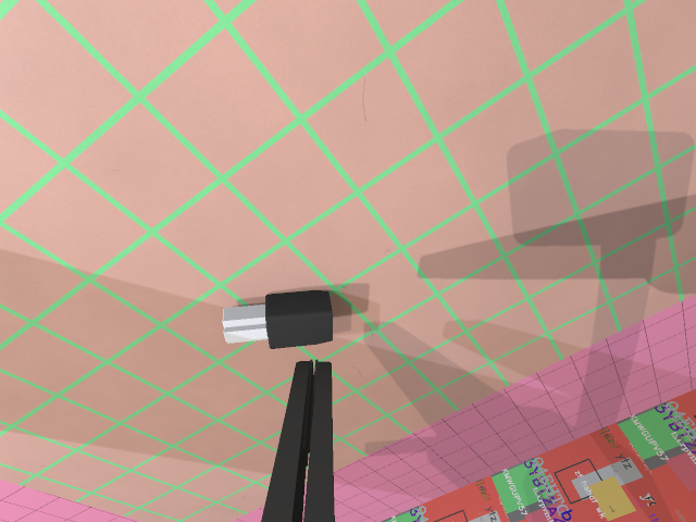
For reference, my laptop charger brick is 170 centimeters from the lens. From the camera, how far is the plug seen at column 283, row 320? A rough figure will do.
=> ~15 centimeters.
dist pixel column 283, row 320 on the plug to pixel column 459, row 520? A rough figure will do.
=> ~53 centimeters.
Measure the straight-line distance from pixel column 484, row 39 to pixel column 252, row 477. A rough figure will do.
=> ~24 centimeters.
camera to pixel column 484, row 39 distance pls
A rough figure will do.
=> ~11 centimeters.
